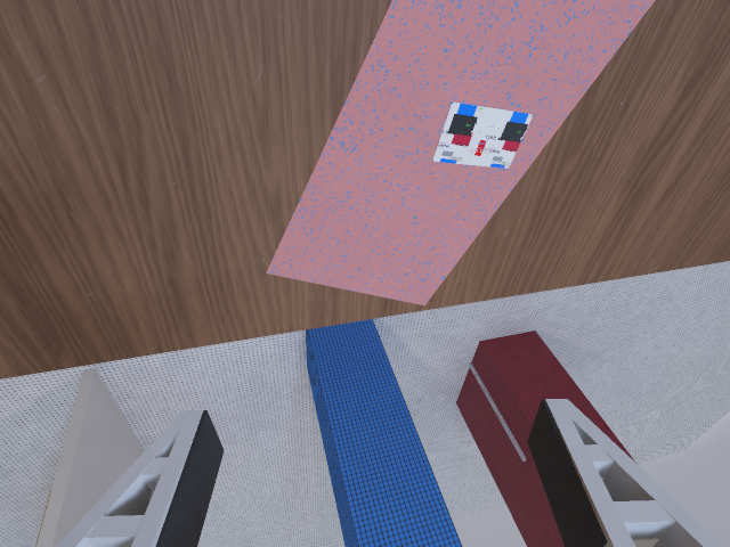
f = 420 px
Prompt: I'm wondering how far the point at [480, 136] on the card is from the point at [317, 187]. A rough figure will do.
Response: About 16 centimeters

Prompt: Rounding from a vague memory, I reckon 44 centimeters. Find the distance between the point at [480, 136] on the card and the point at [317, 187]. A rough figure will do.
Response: About 16 centimeters

